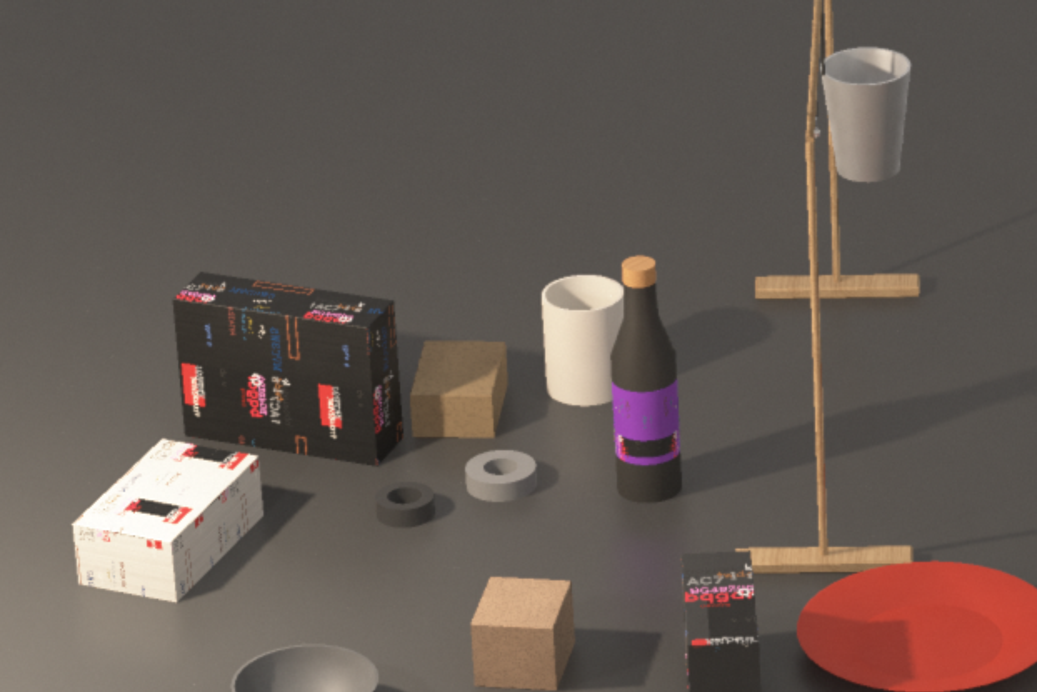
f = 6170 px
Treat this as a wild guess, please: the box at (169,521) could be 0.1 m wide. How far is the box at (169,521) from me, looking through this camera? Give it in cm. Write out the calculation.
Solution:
True span: about 12.0 cm
Endpoints: (123, 475), (212, 564)
Span in pixels = sqrt((212 - 123)^2 + (564 - 475)^2) = 126 px
Depth = focal length * true span / span in pixels = 6170 * 12.0 / 126 = 587.6 cm
